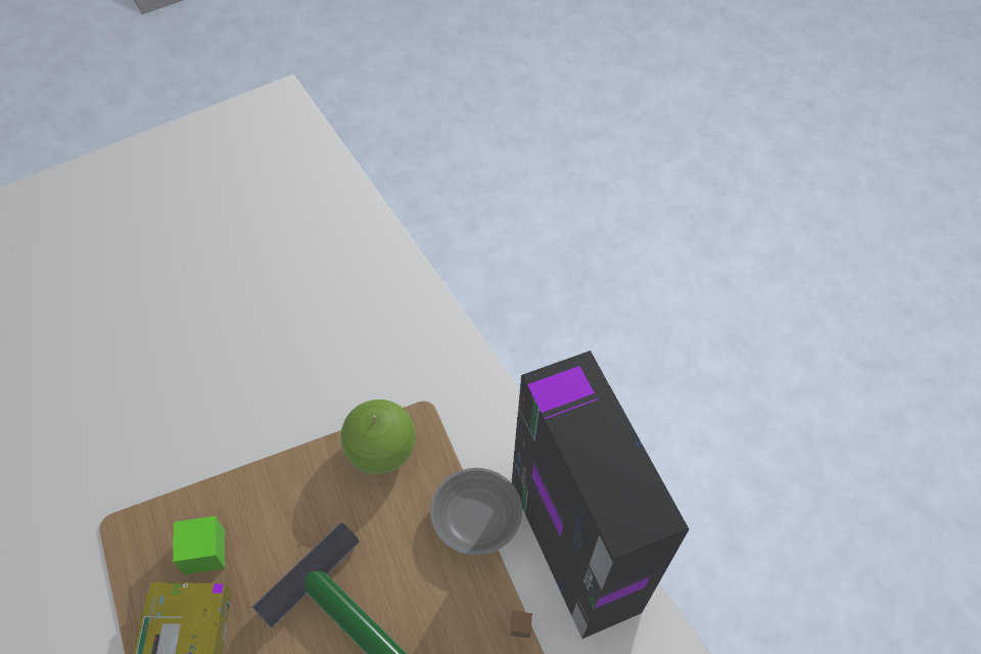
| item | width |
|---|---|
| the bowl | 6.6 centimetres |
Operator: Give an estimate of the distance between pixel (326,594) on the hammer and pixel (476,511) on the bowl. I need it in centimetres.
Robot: 12.2 centimetres.
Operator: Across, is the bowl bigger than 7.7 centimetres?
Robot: No.
